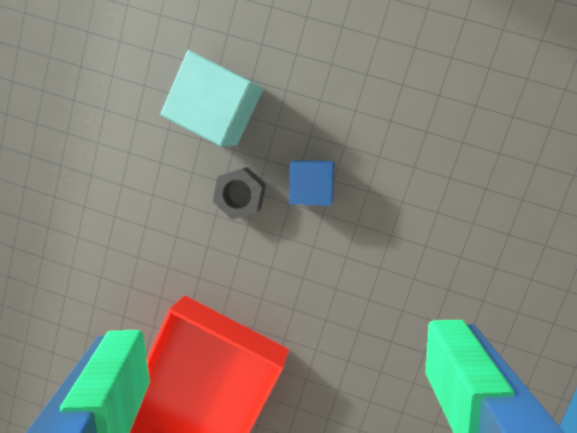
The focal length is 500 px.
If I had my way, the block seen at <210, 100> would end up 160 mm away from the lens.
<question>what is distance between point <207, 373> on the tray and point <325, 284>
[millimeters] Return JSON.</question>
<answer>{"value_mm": 141}</answer>
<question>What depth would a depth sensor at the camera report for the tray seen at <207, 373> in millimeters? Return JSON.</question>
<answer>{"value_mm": 470}</answer>
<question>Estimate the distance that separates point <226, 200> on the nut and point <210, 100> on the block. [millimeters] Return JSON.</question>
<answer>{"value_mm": 90}</answer>
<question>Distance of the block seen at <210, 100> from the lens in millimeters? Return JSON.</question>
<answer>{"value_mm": 378}</answer>
